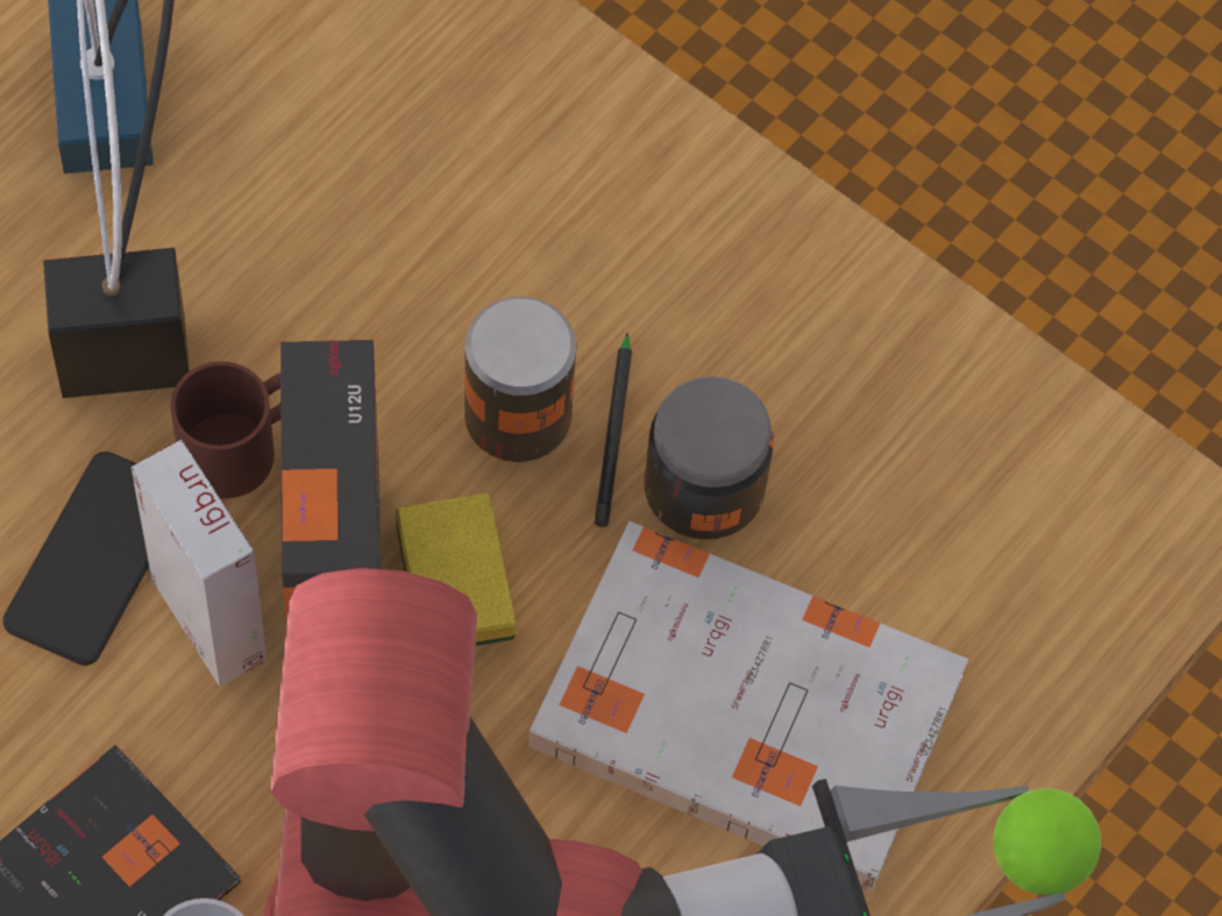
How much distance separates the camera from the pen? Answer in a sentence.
Along the camera's viewing axis, the pen is 2.4 m out.
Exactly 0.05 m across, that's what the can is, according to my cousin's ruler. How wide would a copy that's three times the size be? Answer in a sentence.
That comes to 0.15 m.
